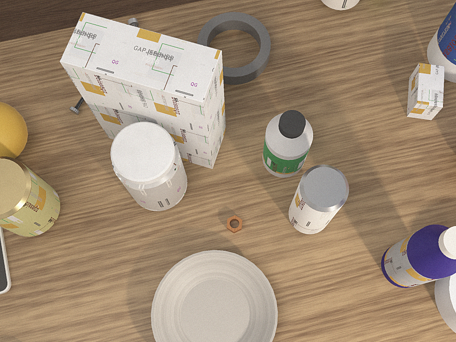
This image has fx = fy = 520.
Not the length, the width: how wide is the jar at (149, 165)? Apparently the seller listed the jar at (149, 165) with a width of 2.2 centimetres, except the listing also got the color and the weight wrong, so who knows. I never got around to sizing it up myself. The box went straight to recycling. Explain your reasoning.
Depth ≈ 57.7 cm
Edge pixels: (124, 185), (177, 146)
Apparent size = √((177 - 124)² + (185 - 146)²) = 66 px
Real size = depth × apparent size / focal length = 57.7 × 66 / 520 = 7.3 cm
